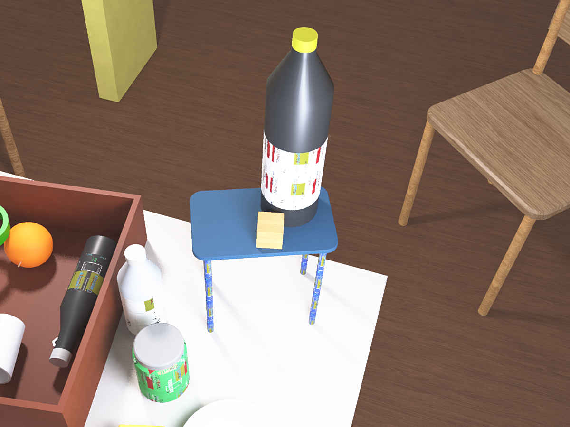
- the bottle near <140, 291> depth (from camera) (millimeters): 1042
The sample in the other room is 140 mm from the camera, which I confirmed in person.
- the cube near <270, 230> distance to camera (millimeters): 988
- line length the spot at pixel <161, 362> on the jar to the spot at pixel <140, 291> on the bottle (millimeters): 114
